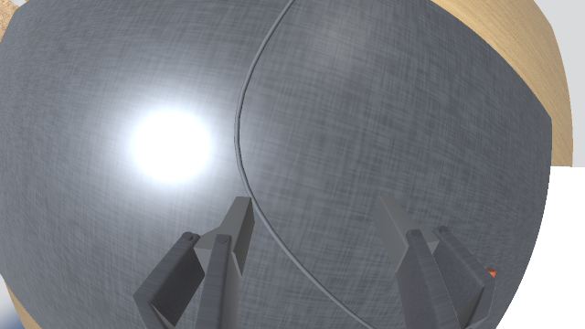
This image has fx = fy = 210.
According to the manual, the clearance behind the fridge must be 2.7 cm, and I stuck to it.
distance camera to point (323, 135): 12.4 cm
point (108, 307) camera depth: 11.4 cm
